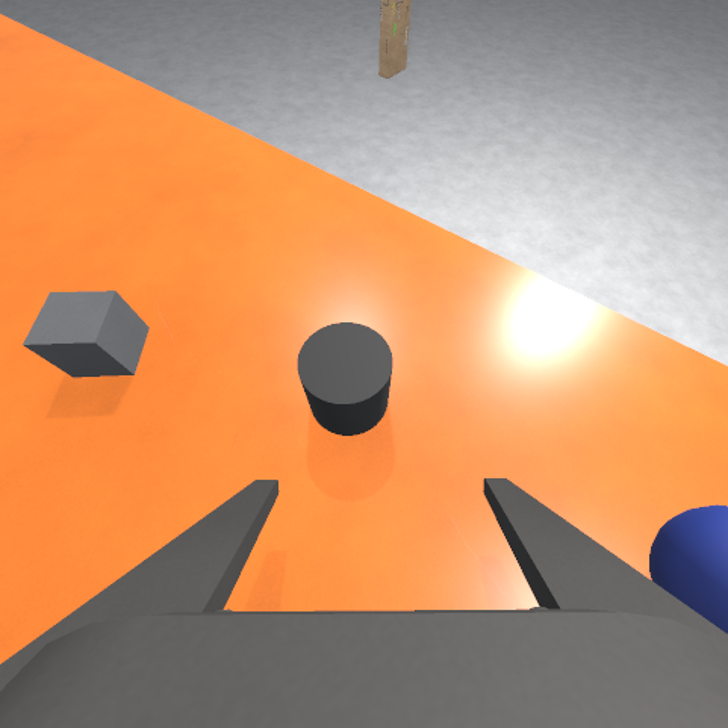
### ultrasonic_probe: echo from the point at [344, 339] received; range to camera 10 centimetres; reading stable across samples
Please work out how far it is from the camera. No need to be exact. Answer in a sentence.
The camera is 10 centimetres from the point at [344, 339].

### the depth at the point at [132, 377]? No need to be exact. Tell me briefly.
Depth: 12 centimetres.

